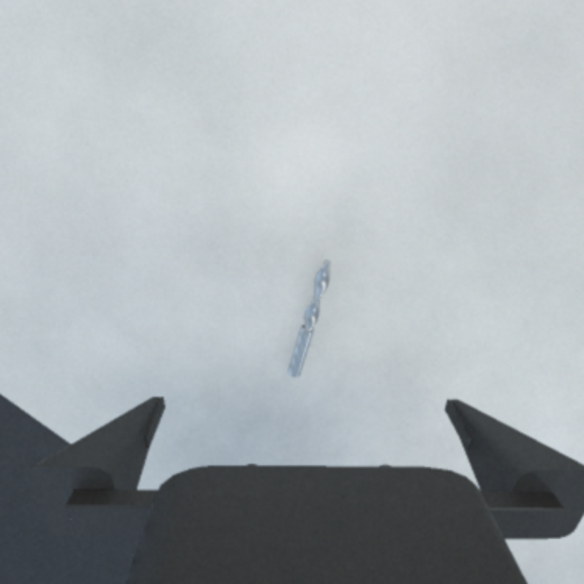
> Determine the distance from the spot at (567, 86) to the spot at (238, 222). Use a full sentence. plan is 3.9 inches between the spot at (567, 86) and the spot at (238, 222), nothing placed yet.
A straight line from the spot at (567, 86) to the spot at (238, 222) would be 6.1 inches long.
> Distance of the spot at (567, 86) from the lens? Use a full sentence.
The range from the camera to the spot at (567, 86) is 7 inches.
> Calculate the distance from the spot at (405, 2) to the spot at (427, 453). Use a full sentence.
A string stretched from the spot at (405, 2) to the spot at (427, 453) would measure 9.6 inches.
